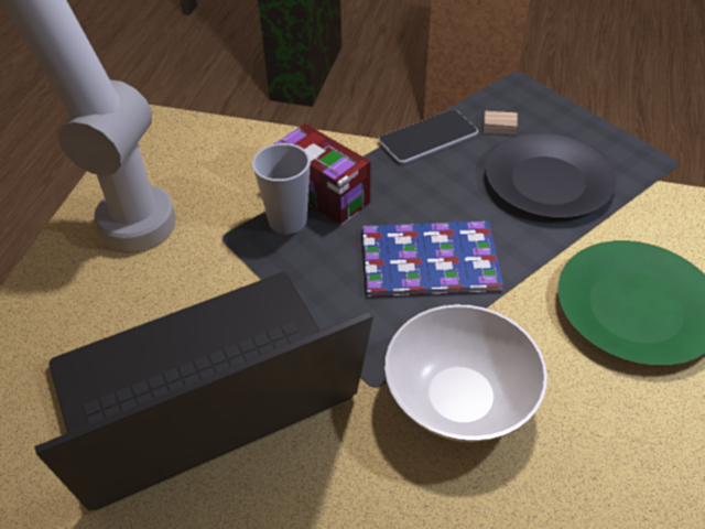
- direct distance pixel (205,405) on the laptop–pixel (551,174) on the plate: 26 inches.
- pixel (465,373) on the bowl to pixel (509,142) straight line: 17 inches.
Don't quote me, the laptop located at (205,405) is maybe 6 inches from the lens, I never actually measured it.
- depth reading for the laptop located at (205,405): 27 inches.
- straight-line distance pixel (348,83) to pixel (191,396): 89 inches.
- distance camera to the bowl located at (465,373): 35 inches.
